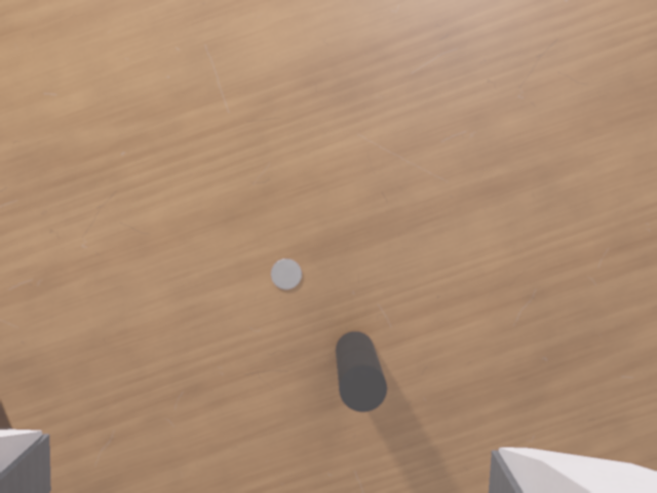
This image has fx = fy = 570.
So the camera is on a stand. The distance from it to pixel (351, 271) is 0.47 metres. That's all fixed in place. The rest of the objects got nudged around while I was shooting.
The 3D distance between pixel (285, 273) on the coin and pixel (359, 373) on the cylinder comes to 0.117 metres.
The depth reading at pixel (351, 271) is 0.47 metres.
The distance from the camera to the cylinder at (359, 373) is 0.385 metres.
